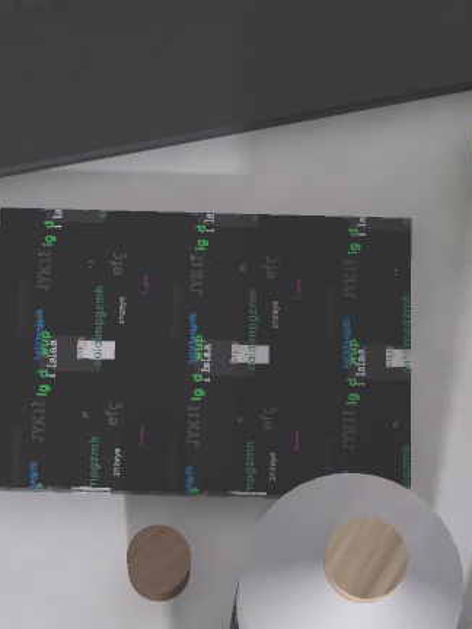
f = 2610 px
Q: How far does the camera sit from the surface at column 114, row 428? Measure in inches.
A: 50.1 inches
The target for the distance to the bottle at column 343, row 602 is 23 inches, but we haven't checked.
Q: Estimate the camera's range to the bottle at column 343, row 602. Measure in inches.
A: 38.6 inches
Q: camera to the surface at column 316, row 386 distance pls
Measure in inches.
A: 50.4 inches
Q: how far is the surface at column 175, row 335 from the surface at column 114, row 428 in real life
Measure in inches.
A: 2.2 inches
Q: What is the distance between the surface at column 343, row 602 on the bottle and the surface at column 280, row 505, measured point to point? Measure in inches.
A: 2.8 inches
